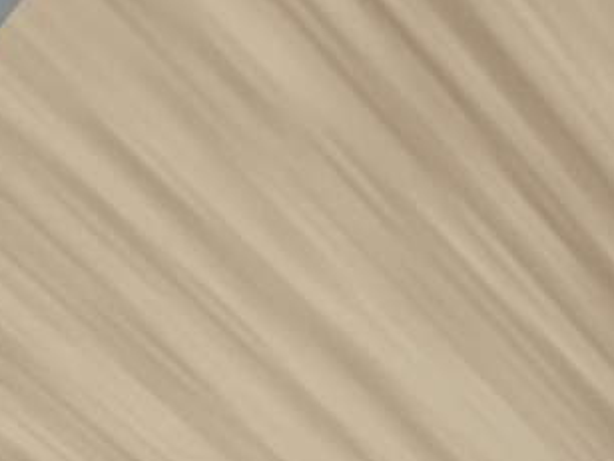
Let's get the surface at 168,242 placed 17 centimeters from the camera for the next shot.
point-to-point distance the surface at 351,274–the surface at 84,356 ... 6.3 centimeters
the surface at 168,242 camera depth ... 14.5 centimeters
